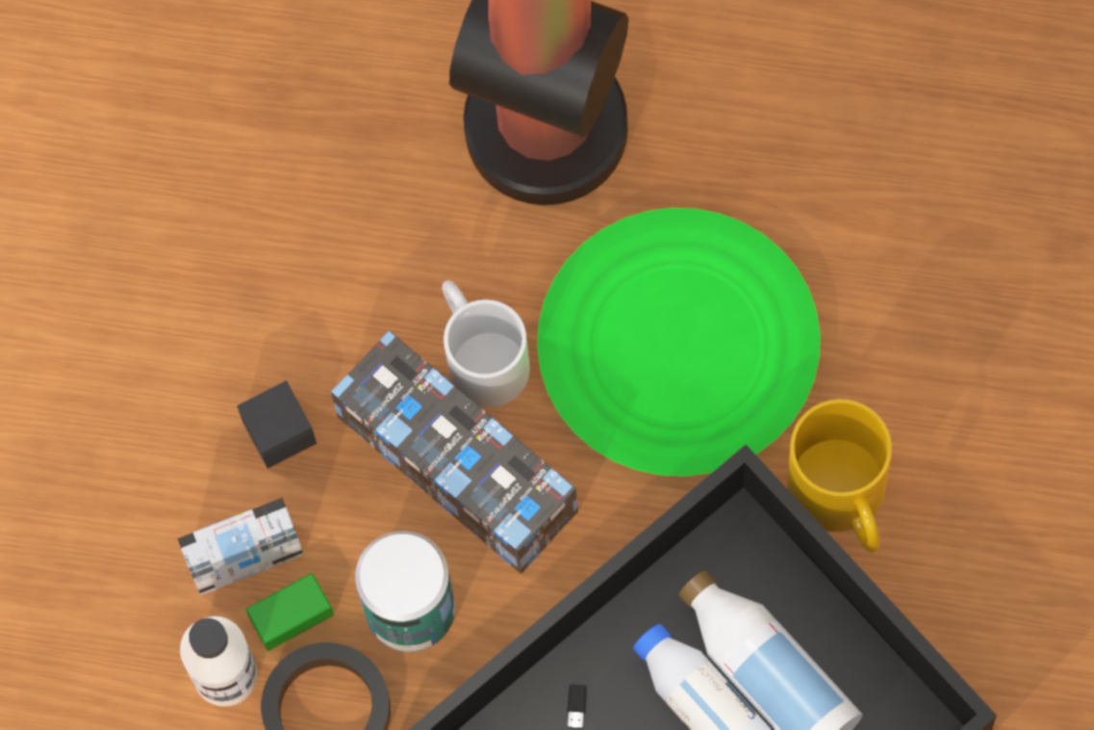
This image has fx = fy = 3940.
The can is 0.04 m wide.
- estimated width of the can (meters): 0.04
